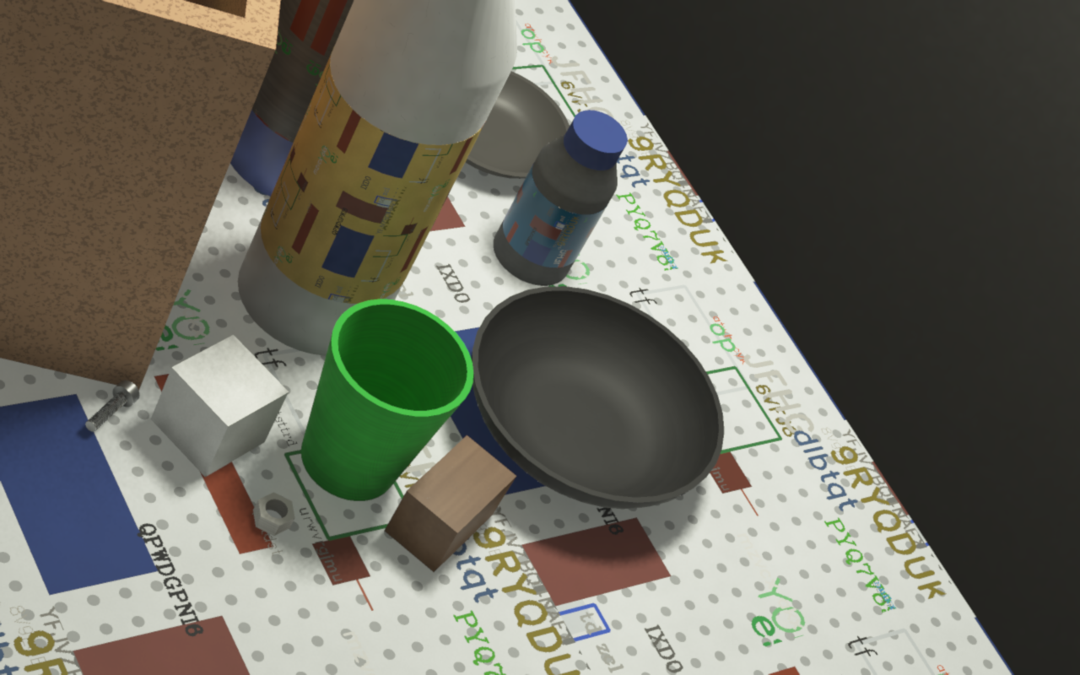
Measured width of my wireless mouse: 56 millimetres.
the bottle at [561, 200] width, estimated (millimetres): 43
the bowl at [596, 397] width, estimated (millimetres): 134
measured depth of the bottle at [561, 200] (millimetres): 1128
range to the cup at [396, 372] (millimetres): 1035
